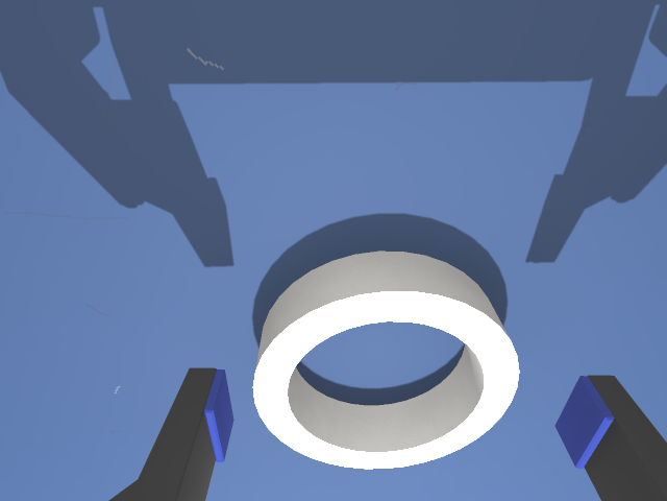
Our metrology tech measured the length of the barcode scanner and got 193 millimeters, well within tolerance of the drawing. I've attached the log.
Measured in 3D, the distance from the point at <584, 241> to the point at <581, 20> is 76 millimeters.
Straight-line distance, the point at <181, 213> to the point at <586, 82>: 135 millimeters.
